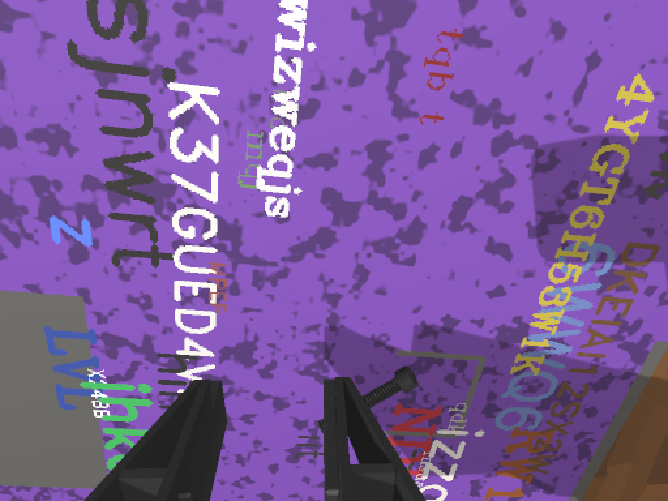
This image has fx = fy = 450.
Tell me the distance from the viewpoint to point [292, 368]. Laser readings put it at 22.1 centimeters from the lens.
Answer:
22.1 centimeters
